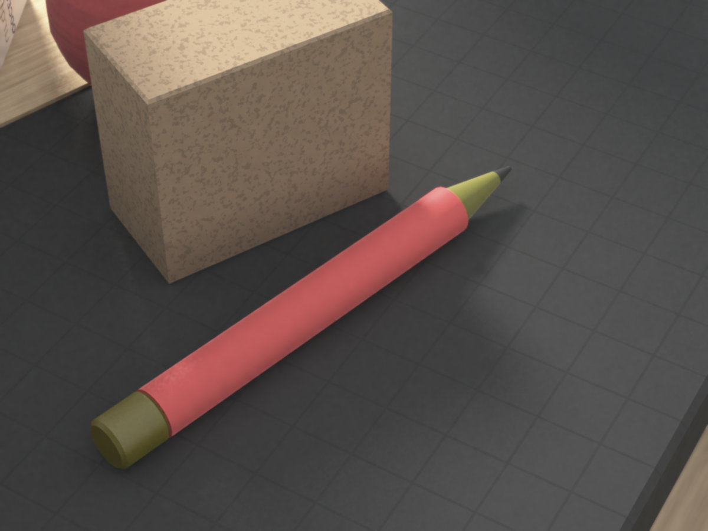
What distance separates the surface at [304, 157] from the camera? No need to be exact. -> 41 cm
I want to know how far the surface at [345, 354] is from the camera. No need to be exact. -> 39 cm
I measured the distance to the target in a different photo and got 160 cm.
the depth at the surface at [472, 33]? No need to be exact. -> 49 cm
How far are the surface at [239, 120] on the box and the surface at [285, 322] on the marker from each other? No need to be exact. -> 5 cm
